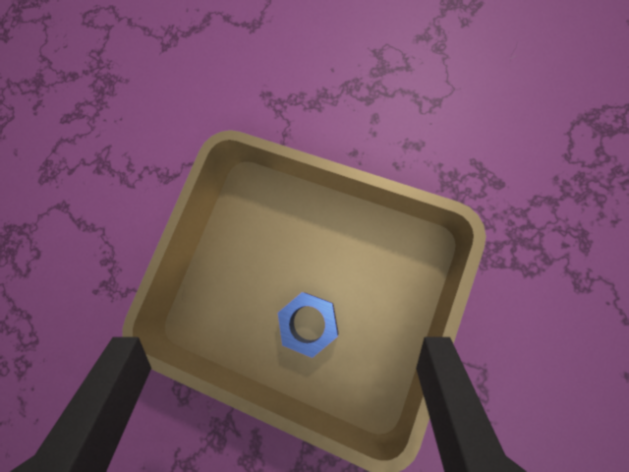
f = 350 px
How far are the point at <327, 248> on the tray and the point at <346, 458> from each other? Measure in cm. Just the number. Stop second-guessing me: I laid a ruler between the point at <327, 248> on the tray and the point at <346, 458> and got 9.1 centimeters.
9.1

